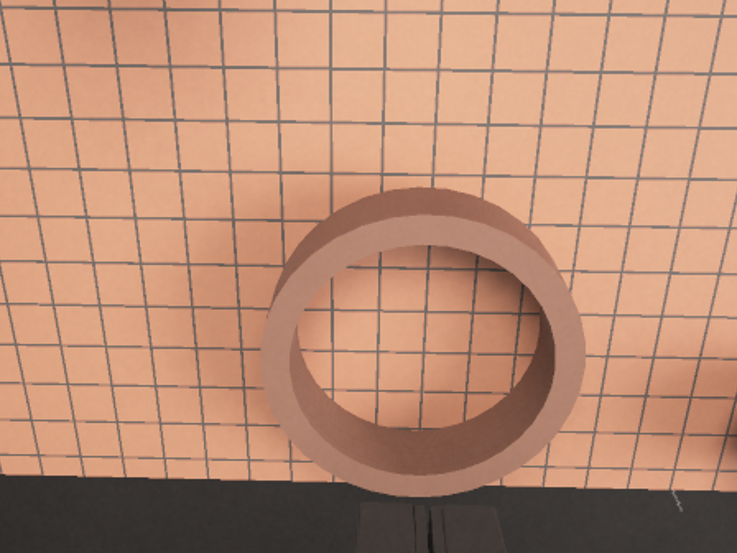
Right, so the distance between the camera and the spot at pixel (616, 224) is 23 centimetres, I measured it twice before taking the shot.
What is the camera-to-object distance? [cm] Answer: 23 centimetres
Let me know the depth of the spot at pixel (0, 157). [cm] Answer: 22.4 centimetres
